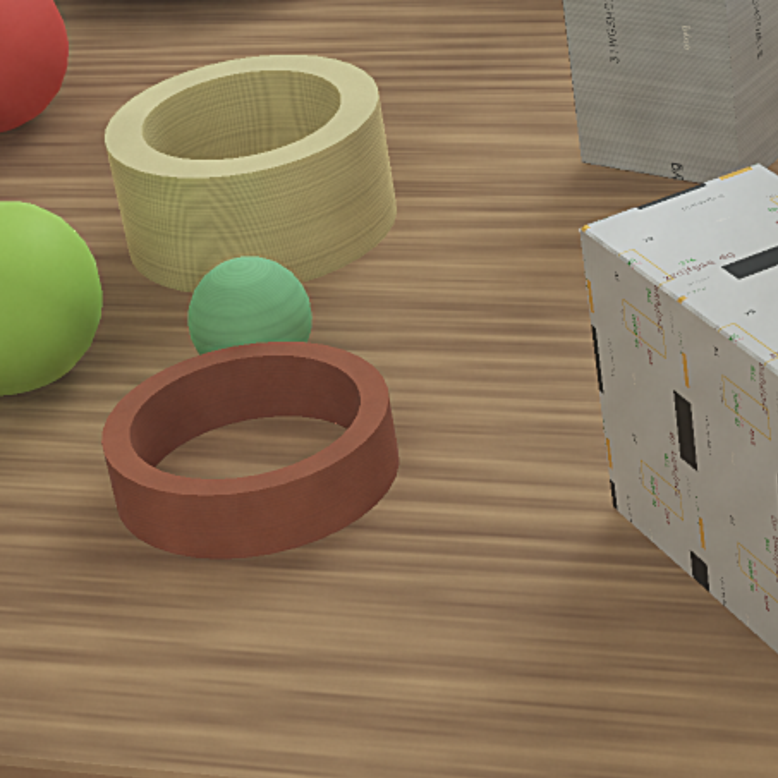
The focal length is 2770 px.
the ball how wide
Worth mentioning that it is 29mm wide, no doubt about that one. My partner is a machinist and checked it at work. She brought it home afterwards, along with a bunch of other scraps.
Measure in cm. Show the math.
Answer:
Actual span = 2.9 cm (given)
So the width is 2.9 cm.
